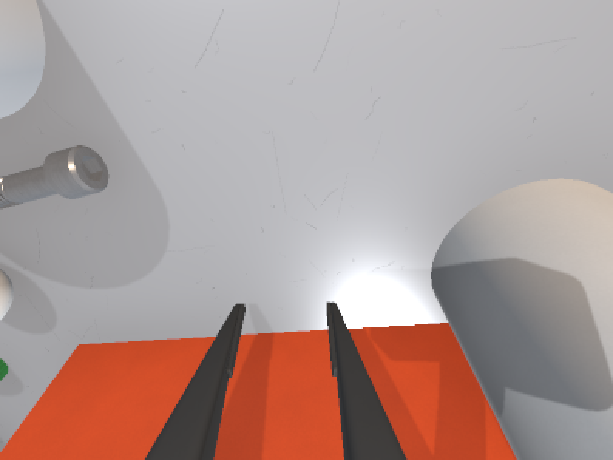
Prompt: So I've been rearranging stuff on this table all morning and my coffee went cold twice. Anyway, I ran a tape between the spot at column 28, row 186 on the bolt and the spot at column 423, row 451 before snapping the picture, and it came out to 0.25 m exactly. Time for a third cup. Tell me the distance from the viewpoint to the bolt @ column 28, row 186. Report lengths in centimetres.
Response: 15.9 cm

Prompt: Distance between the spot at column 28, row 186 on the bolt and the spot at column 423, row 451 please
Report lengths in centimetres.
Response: 25 cm

